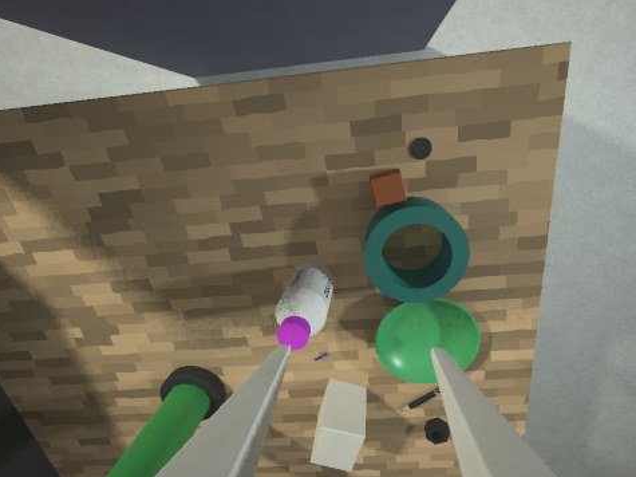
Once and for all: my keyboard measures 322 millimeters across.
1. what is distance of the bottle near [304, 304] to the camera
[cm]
30 cm.
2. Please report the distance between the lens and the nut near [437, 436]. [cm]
43.5 cm.
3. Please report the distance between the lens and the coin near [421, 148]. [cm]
30.9 cm.
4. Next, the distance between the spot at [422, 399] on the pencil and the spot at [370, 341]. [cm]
12.5 cm.
